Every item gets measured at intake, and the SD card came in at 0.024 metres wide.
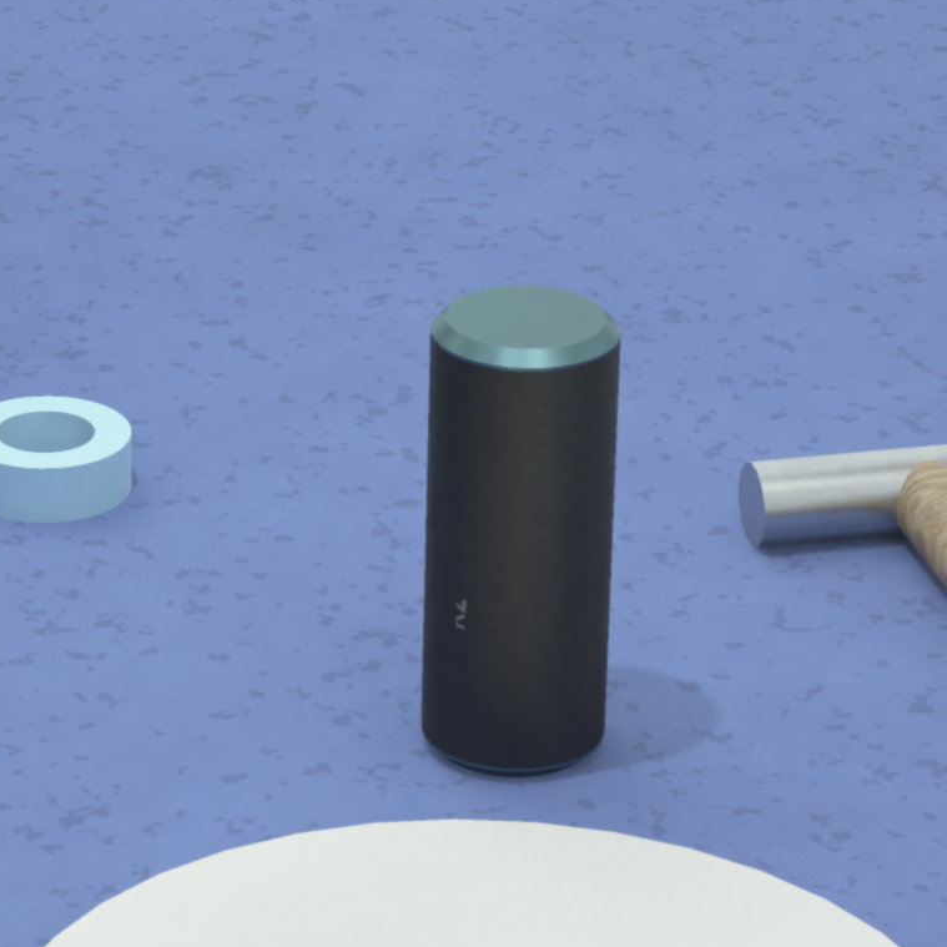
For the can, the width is 0.05 metres.
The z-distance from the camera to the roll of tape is 1.65 metres.
